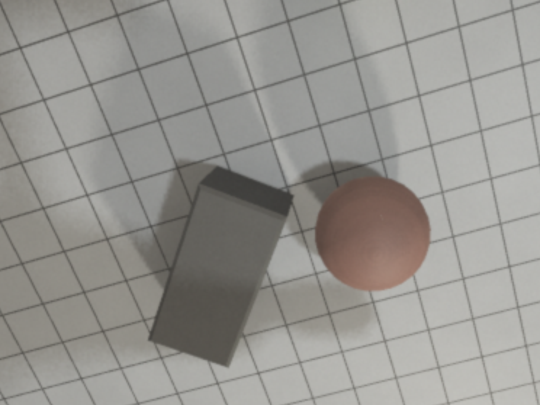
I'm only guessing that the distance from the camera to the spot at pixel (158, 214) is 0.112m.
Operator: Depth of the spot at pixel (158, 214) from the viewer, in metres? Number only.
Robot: 0.207
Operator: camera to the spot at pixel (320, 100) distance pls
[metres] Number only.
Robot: 0.188
